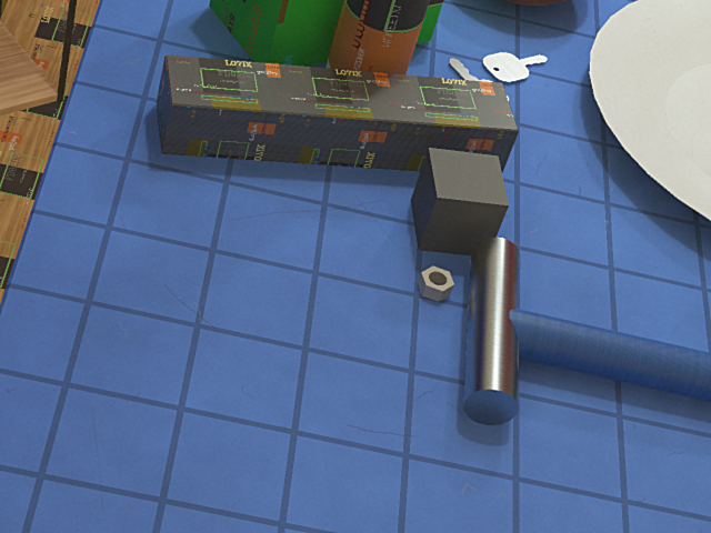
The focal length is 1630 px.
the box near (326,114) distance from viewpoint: 0.896 m.
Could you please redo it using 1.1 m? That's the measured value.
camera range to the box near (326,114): 1.1 m.
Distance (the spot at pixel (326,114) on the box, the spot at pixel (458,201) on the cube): 0.111 m.
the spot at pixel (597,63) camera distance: 1.252 m.
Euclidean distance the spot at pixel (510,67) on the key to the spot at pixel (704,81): 0.166 m.
